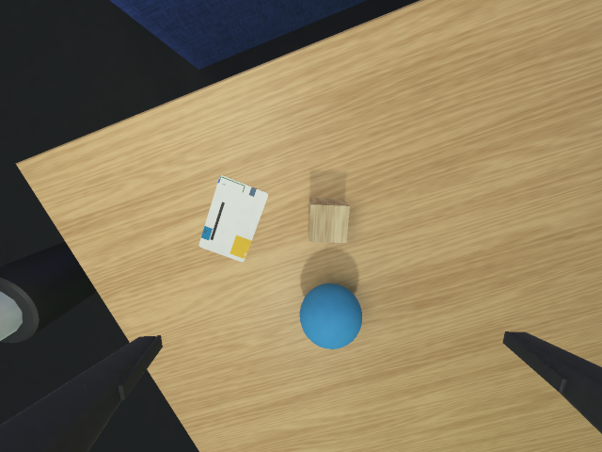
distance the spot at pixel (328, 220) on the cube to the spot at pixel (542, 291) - 0.28m
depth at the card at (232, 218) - 0.284m
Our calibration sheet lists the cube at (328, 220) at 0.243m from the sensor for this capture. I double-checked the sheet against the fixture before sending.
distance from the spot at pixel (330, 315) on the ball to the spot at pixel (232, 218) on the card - 0.142m
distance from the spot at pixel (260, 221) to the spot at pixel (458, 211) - 0.213m
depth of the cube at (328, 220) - 0.243m
